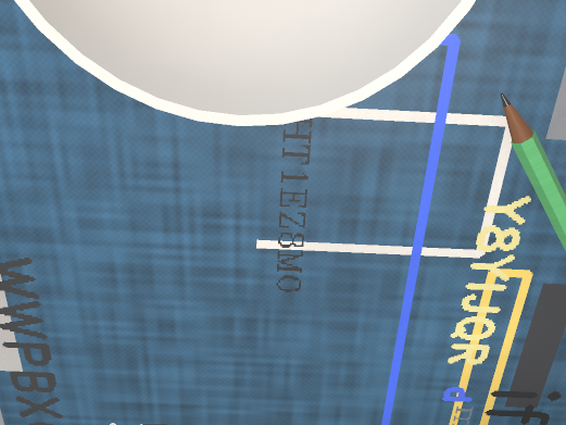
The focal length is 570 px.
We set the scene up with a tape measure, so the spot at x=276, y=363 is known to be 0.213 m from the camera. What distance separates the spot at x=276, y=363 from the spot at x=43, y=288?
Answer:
0.086 m
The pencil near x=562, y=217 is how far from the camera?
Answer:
0.173 m
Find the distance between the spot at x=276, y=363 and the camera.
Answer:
0.213 m
